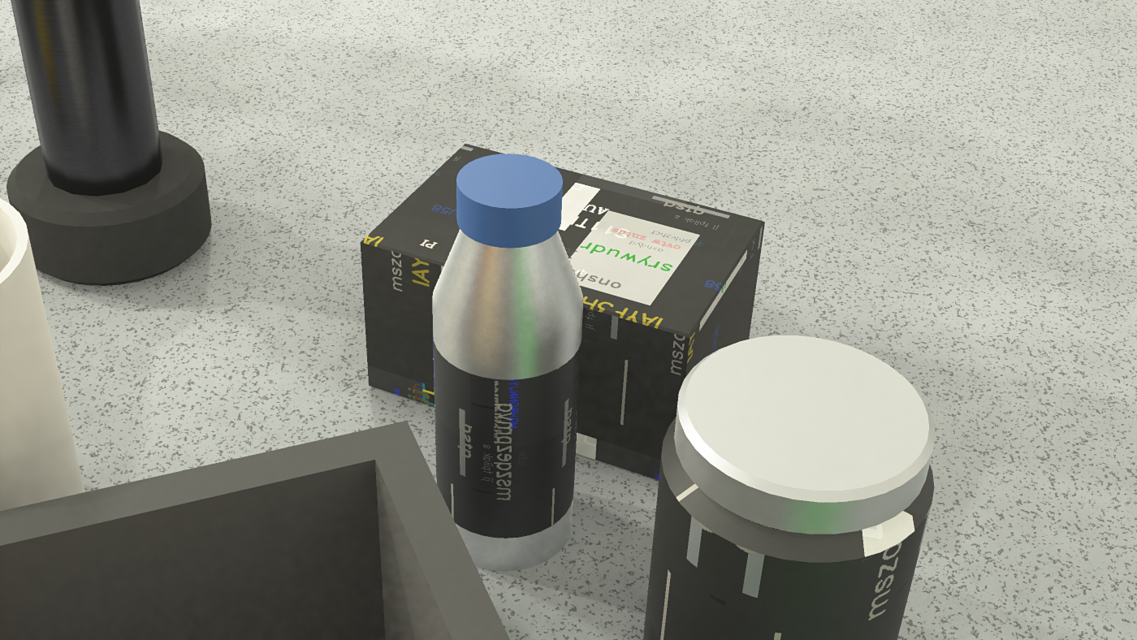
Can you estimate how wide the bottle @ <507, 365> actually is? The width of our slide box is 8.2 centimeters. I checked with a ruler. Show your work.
Depth: about 43.0 cm
Edges: (434, 362), (580, 362)
Size in the image = 580 - 434 = 146 px
Focal length: about 1440 px
Actual size = depth * size in the image / focal length = 43.0 * 146 / 1440 = 4.4 cm
